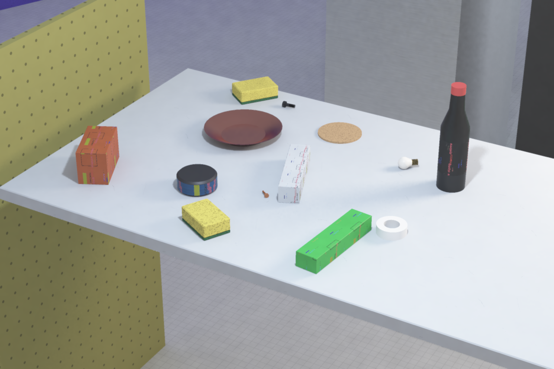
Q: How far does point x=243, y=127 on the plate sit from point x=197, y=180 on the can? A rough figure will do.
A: roughly 0.3 m
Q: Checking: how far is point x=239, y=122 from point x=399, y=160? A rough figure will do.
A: roughly 0.4 m
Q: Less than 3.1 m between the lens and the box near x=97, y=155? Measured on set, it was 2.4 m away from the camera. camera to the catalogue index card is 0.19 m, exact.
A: yes
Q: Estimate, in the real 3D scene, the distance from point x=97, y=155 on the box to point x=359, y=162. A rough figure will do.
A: roughly 0.6 m
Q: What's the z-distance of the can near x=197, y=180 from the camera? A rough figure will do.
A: roughly 2.4 m
